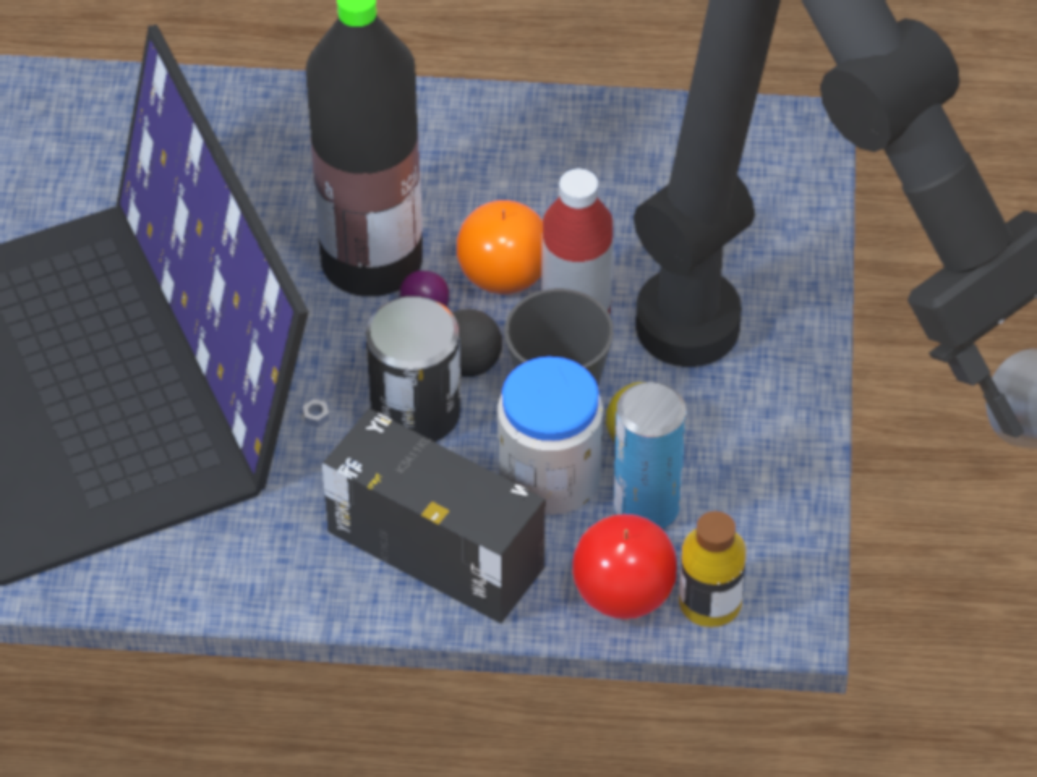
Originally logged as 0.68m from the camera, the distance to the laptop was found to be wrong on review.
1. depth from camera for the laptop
roughly 2.73m
